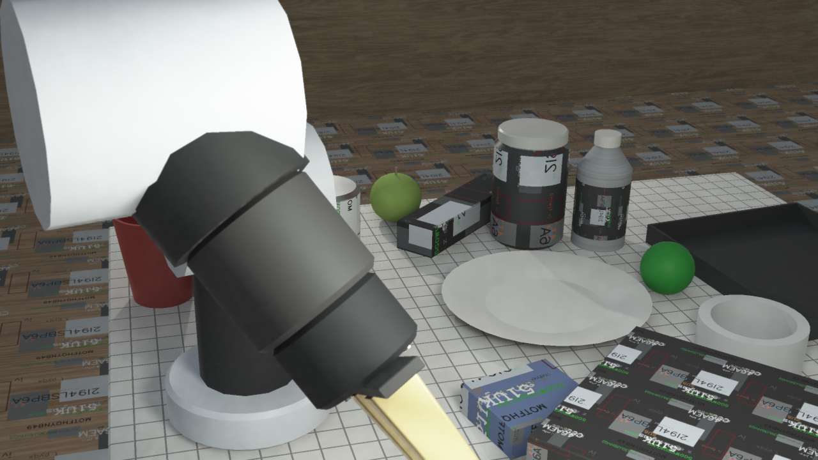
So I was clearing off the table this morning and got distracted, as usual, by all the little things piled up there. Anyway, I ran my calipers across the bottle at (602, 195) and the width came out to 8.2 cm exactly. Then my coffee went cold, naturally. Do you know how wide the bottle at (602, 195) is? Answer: Width-wise, the bottle at (602, 195) comes in at 8.2 cm.
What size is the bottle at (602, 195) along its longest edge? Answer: The overall length of the bottle at (602, 195) works out to 19 cm.
